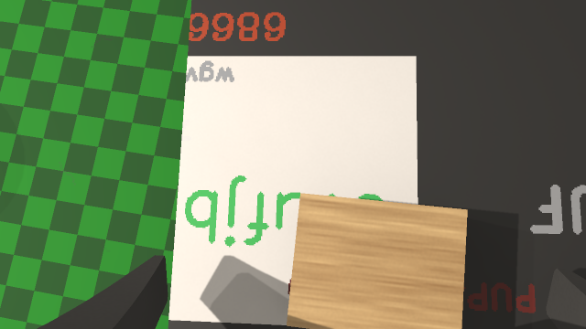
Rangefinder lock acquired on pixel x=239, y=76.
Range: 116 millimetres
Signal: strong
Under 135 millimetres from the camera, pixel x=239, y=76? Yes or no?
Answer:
yes
